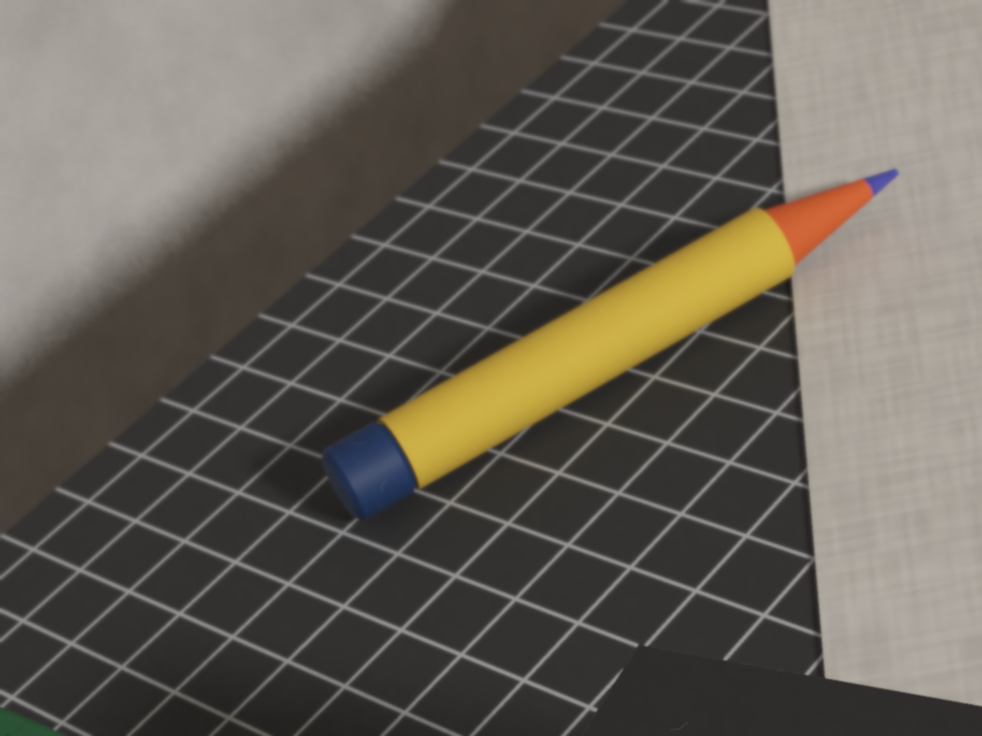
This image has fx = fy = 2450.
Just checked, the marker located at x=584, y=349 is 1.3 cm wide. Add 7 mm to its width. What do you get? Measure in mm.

20

